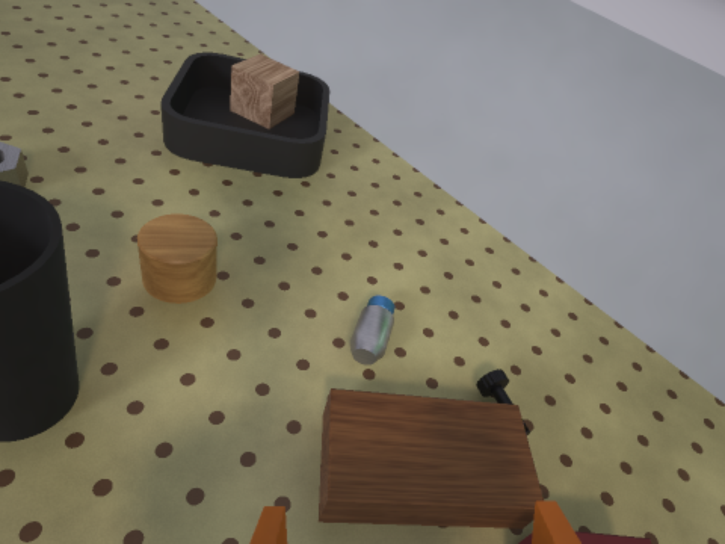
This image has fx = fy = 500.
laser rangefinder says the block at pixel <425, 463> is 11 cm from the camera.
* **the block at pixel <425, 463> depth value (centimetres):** 11
